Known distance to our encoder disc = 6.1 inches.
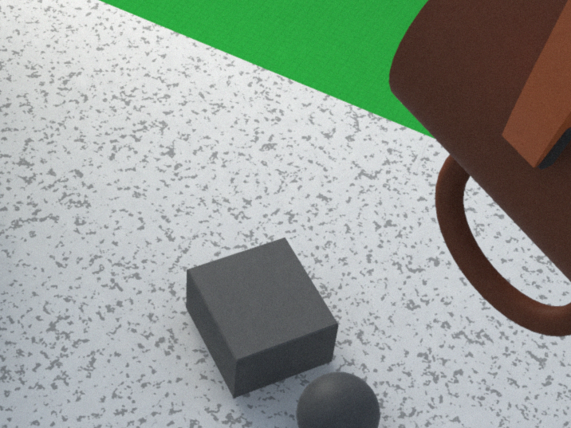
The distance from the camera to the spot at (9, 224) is 27.6 inches.
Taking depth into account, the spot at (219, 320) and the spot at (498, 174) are 11.8 inches apart.
